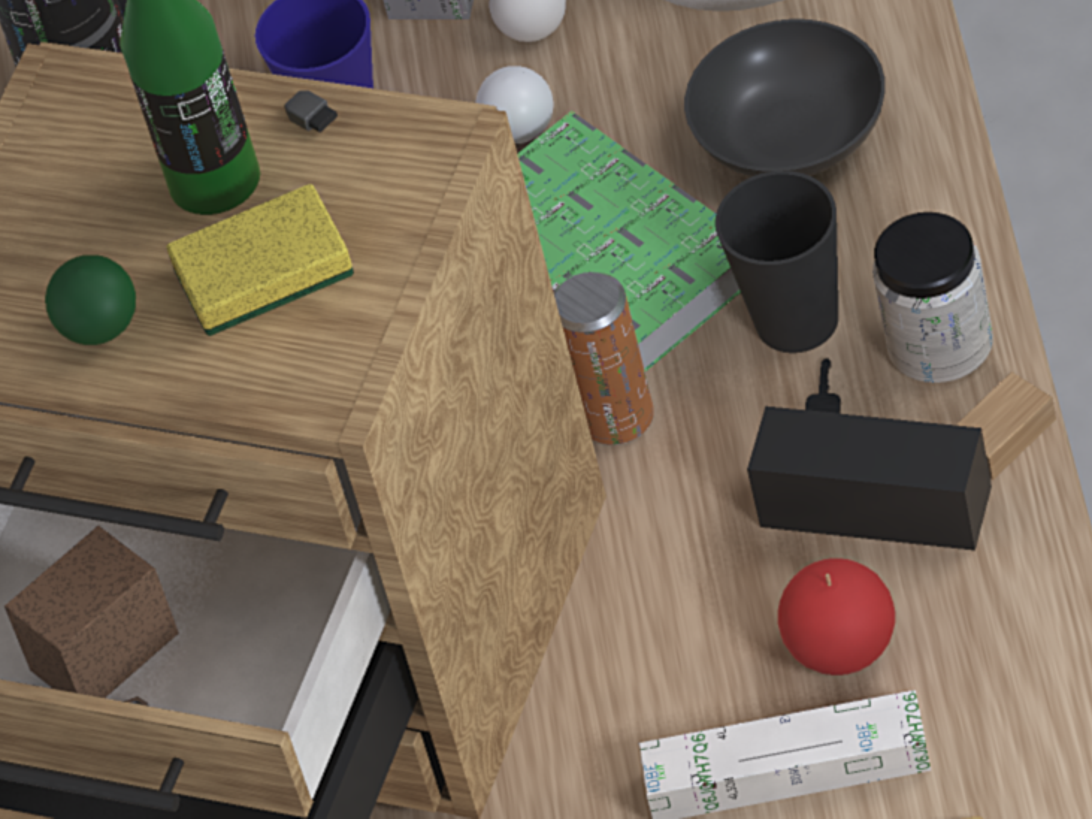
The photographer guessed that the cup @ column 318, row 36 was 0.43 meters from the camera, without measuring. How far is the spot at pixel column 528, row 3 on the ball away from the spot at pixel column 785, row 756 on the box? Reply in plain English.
The distance is about 0.71 meters.

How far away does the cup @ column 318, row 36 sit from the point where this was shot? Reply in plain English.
About 4.11 meters.

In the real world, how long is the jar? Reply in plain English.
It's about 0.12 meters long.

